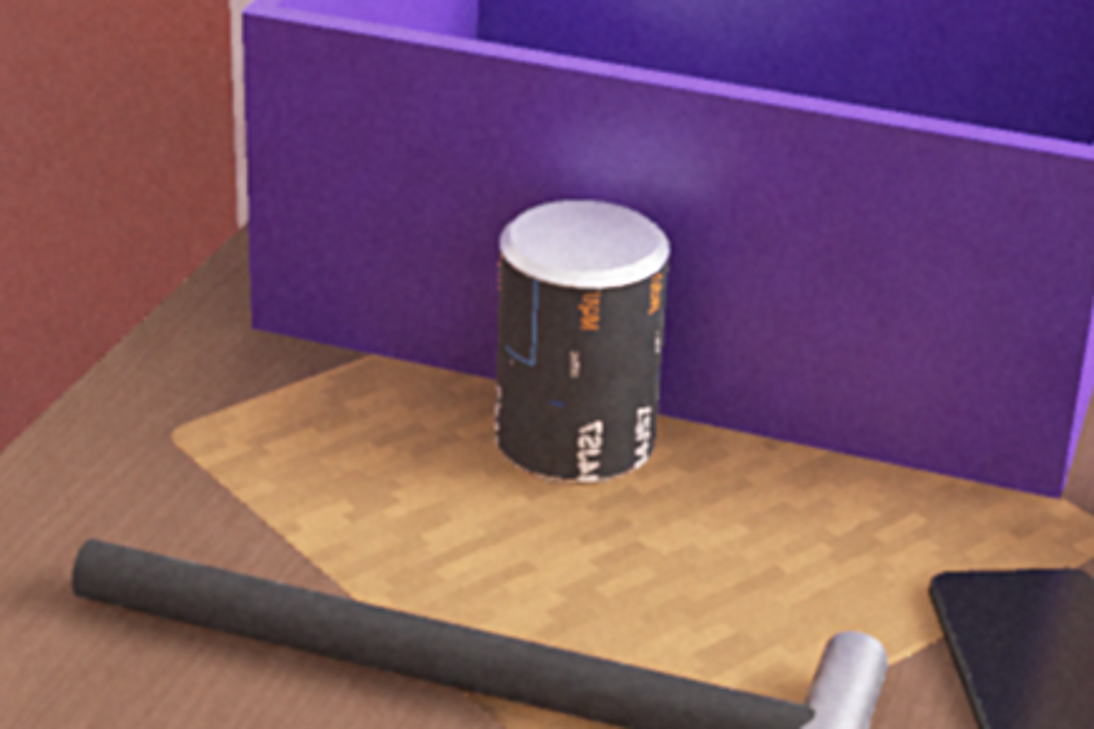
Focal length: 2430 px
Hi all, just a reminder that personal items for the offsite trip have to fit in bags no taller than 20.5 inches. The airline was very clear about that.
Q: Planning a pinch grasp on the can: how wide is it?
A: 2.8 inches
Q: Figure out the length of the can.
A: 5 inches
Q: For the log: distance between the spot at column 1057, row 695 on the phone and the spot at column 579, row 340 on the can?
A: 9.8 inches
